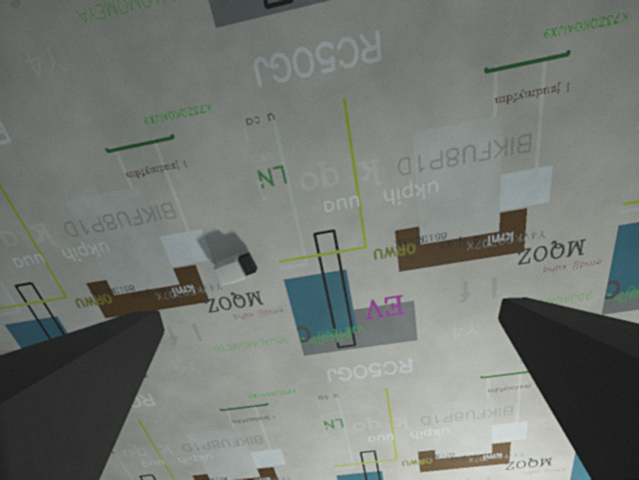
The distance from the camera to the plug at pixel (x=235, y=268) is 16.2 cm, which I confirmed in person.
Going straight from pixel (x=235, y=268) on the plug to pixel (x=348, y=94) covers 10.5 cm.
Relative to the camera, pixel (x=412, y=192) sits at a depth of 15.4 cm.
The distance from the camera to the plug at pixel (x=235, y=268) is 16.2 cm.
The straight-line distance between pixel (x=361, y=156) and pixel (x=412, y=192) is 3.3 cm.
